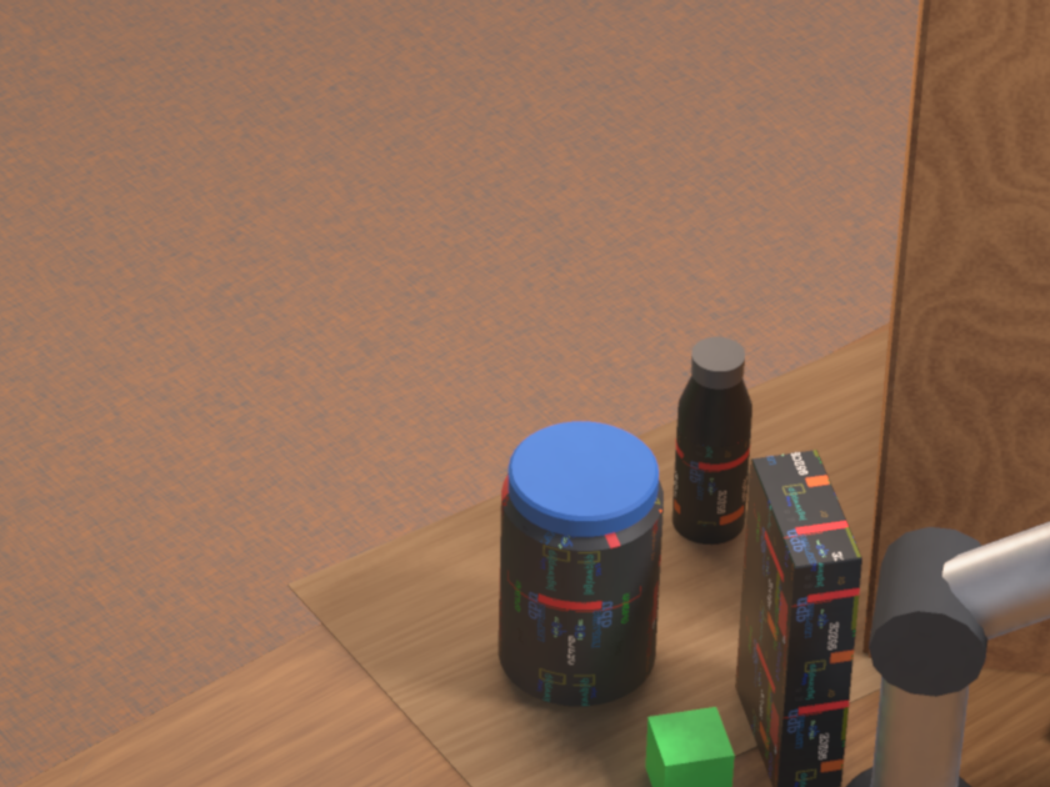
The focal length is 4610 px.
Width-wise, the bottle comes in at 0.04 metres.
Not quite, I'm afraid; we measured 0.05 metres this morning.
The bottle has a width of 0.05 metres.
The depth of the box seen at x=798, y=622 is 2.89 metres.
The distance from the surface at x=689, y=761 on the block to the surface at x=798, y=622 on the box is 0.13 metres.
